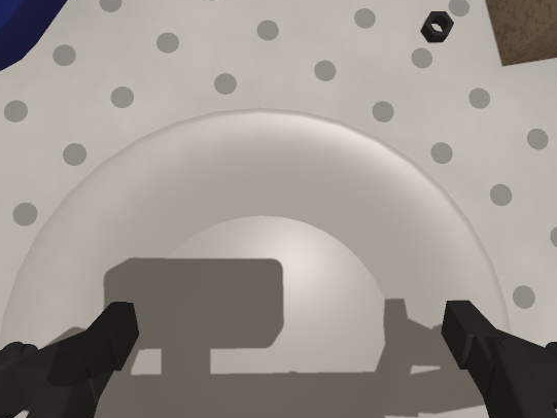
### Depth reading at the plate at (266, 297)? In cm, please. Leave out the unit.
18.5

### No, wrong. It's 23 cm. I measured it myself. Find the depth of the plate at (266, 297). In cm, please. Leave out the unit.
23

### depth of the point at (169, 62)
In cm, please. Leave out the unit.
25.5

